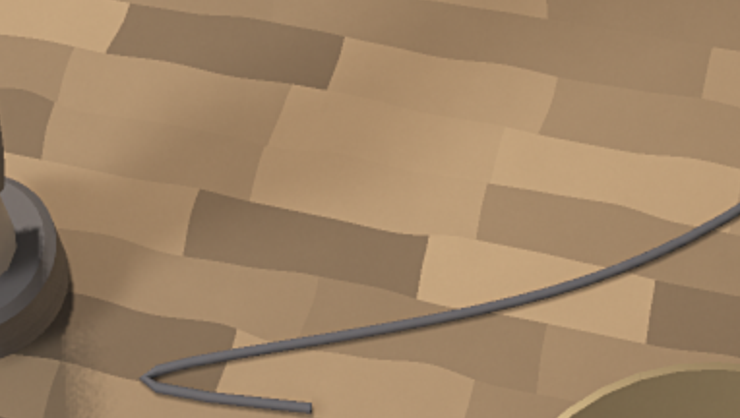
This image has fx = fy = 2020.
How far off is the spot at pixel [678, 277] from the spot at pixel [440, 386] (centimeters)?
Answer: 10.7
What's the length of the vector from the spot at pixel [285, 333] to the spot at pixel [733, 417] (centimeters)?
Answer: 18
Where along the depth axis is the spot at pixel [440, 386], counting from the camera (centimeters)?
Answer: 80.3
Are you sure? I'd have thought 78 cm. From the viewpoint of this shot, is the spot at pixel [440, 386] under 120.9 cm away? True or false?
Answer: True
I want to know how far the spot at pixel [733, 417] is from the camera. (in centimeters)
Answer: 77.4
